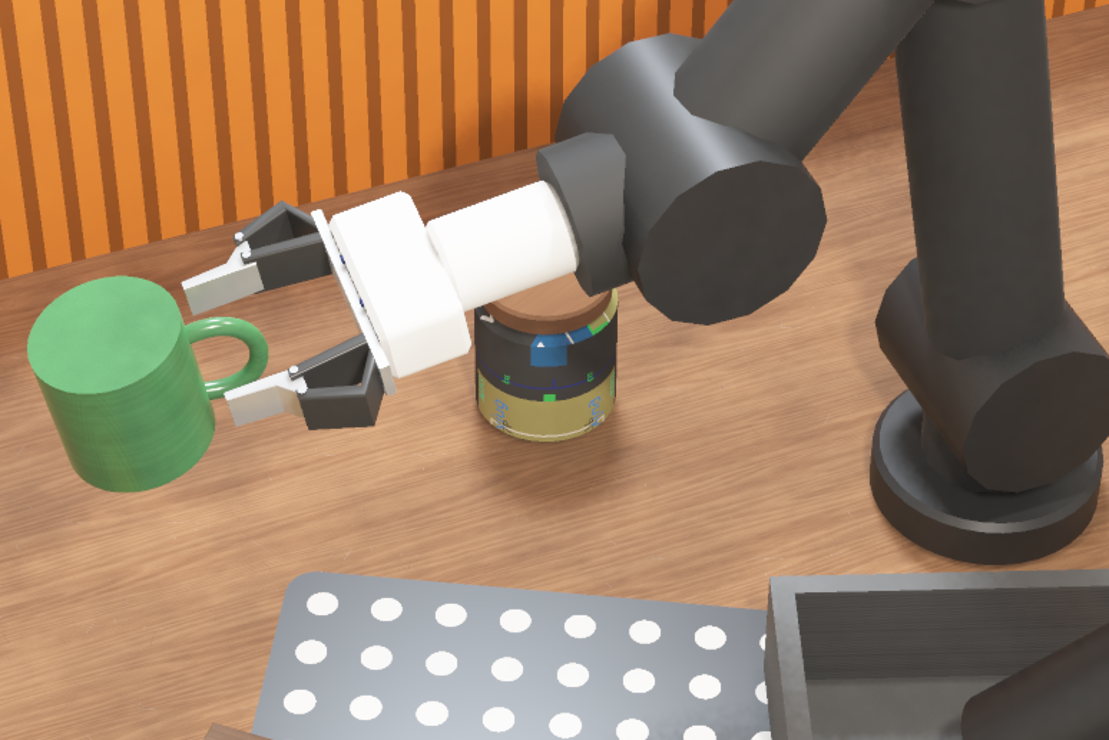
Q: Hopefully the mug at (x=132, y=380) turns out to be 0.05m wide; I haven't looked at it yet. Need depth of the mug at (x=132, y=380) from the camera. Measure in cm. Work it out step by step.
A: Actual span ≈ 10.7 cm
Edges: (43, 310), (213, 435)
Span in pixels = √((213 − 43)² + (435 − 310)²) = 211 px
Focal length ≈ 3220 px
Depth = focal length × actual span / span in pixels = 3220 × 10.7 / 211 = 163.3 cm
